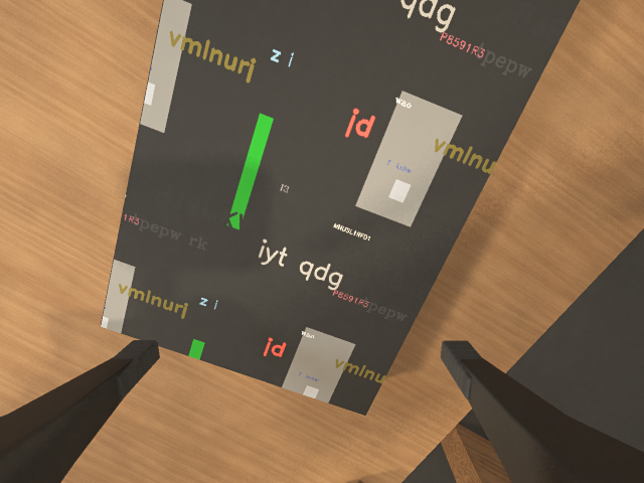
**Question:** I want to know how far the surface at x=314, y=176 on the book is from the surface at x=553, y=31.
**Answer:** About 10.8 centimetres apart.

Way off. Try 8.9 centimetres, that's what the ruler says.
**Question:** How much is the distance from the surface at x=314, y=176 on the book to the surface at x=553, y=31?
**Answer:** I get 8.9 centimetres.

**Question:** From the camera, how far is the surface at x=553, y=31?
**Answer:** 9.2 centimetres.

